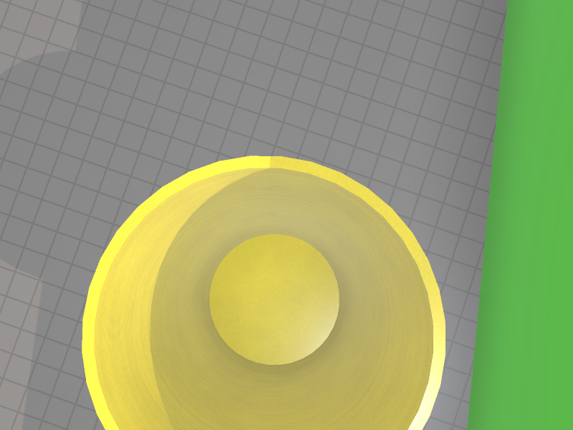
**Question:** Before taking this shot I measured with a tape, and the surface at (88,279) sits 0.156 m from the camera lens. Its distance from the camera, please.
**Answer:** 0.156 m

